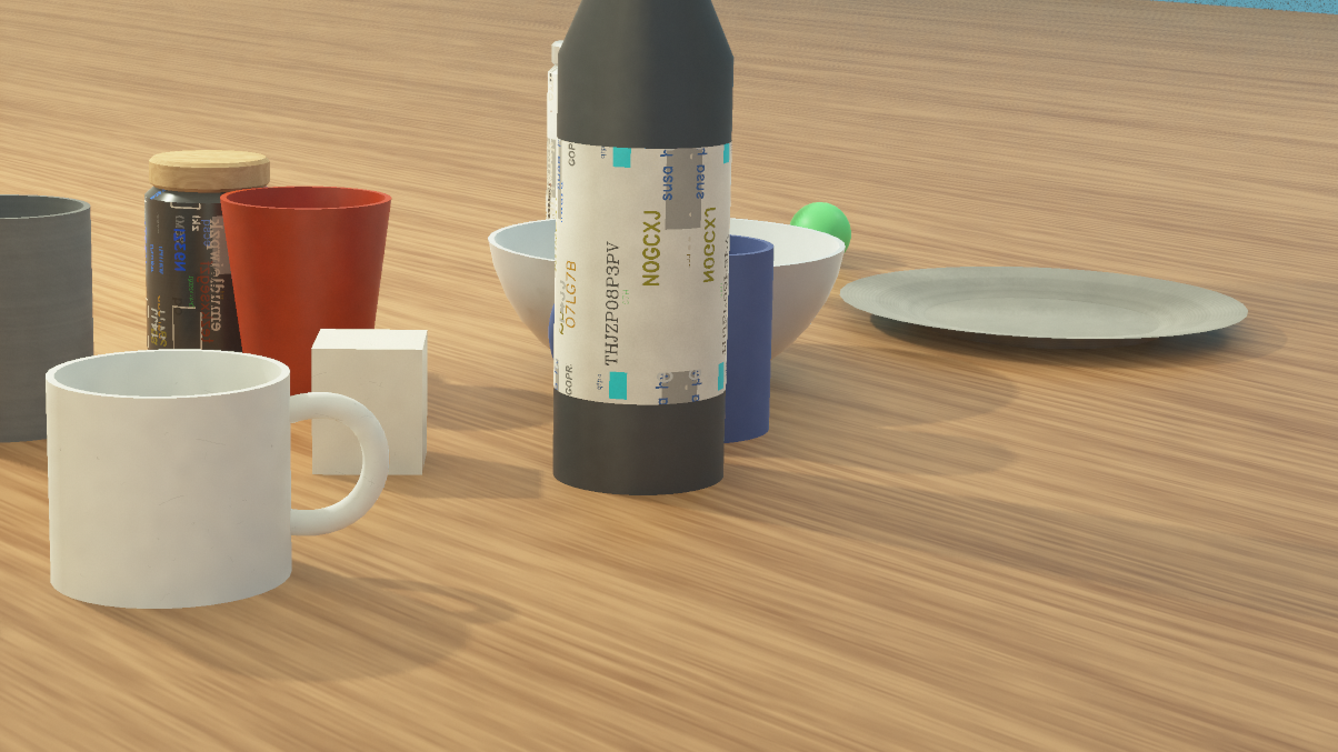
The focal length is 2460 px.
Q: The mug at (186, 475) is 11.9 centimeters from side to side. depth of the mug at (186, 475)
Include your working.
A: Actual size ≈ 11.9 cm, as given
Edge pixels: (48, 482), (387, 473)
Size in pixels = √((387 - 48)² + (482 - 473)²) = 339 px
Depth = focal length · actual size / size in pixels = 2460 · 11.9 / 339 = 86.4 cm
